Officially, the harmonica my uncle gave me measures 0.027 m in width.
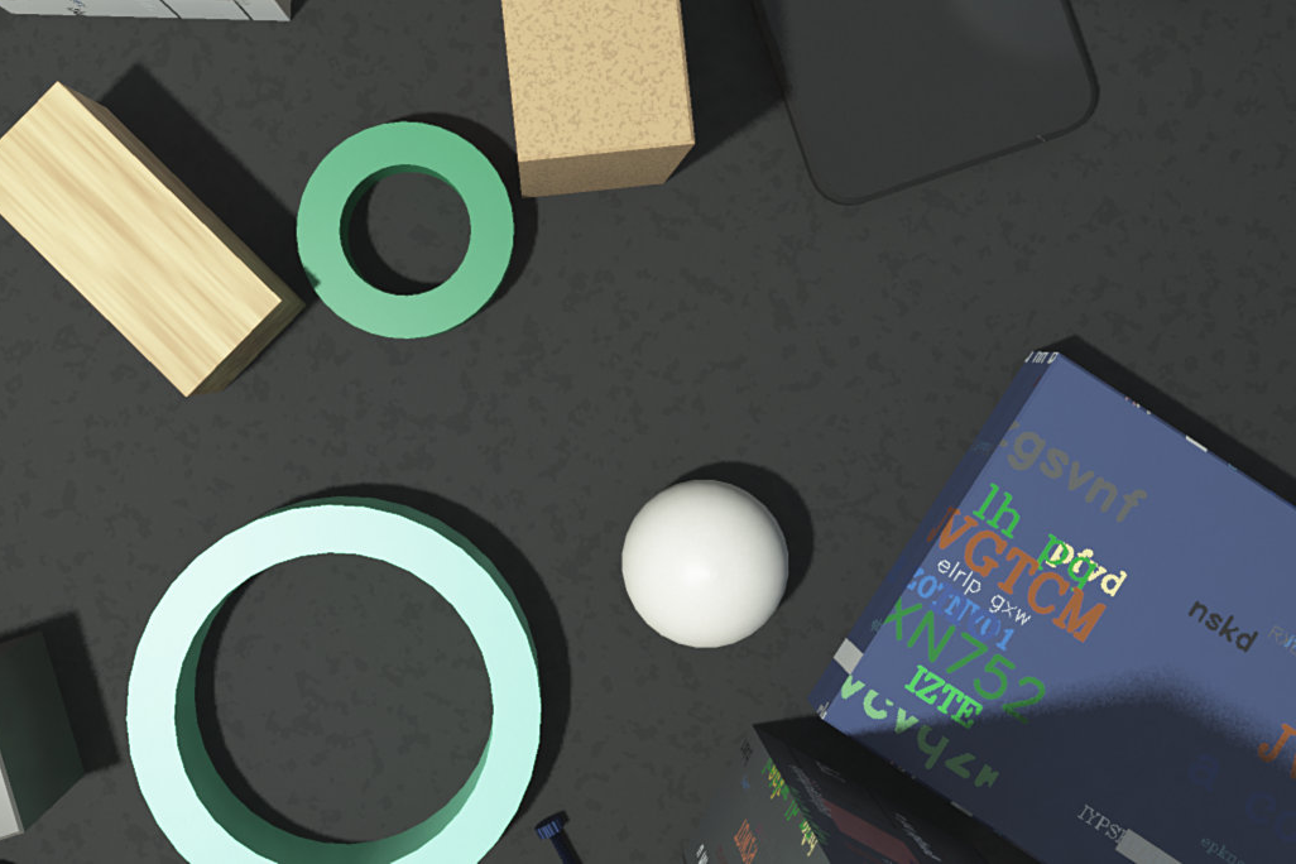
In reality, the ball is 0.038 m wide.
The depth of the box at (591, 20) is 0.342 m.
